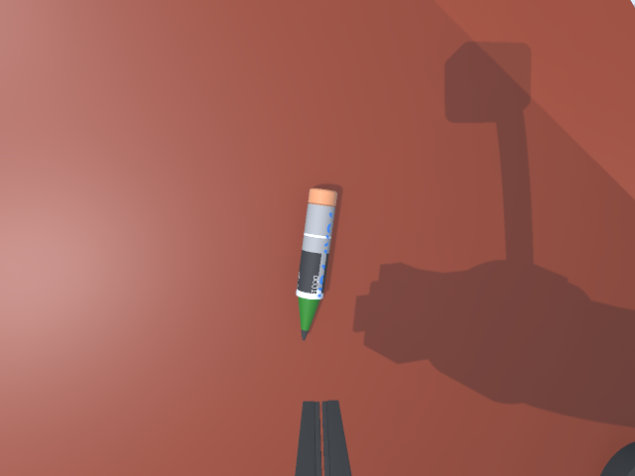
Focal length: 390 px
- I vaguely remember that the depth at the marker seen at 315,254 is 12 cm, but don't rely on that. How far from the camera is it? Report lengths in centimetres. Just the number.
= 24.2
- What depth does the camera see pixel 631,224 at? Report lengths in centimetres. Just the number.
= 32.1
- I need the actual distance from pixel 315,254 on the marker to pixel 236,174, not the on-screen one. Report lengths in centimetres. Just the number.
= 7
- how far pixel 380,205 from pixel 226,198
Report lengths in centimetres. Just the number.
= 10.3
